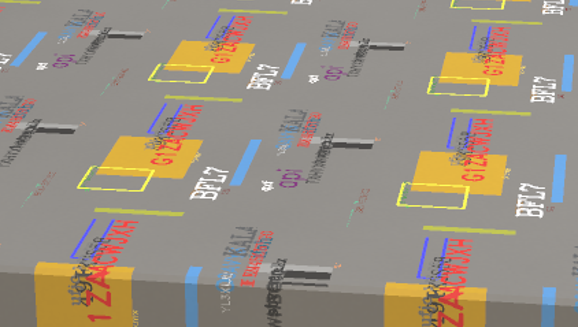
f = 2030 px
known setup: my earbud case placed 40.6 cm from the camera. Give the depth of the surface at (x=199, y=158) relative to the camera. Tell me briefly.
Depth: 34.2 cm.

